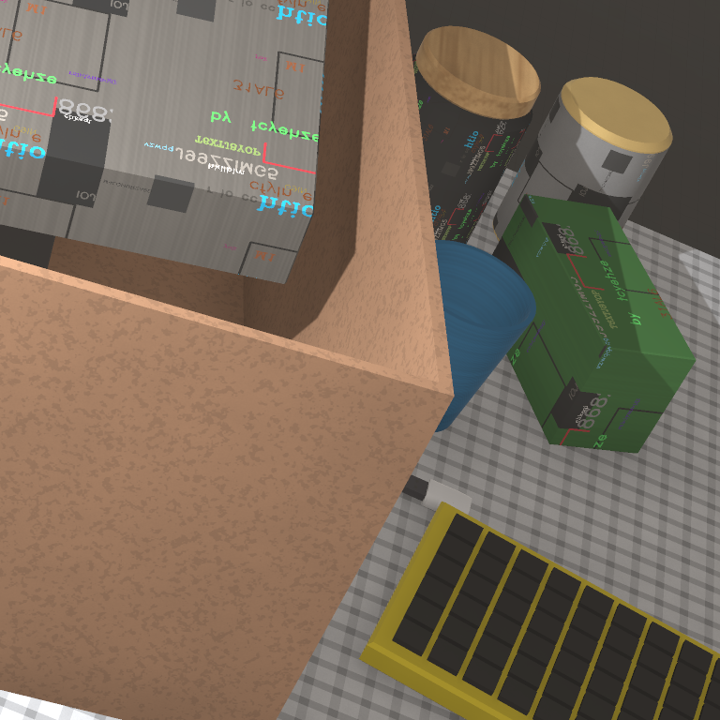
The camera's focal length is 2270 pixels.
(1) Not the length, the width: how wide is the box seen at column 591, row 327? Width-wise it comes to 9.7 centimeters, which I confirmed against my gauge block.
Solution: 9.7 centimeters.
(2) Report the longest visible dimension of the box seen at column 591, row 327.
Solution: 16.3 centimeters.
